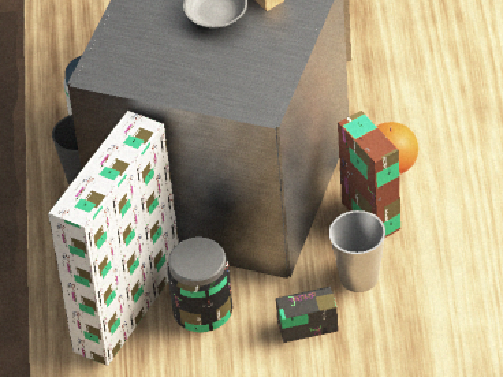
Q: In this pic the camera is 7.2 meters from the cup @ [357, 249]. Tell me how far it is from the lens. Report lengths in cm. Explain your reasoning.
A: Depth ≈ 720.0 cm (from the question)
So the depth is 720.0 cm.
